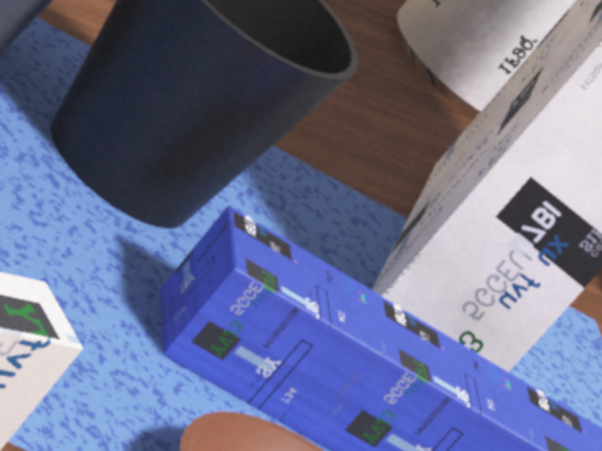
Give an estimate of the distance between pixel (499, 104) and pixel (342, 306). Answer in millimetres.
240 millimeters
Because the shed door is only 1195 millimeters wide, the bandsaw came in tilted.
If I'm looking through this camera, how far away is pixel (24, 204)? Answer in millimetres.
1008 millimeters
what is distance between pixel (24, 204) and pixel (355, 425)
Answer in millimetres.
136 millimeters
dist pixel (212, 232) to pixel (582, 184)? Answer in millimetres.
141 millimeters
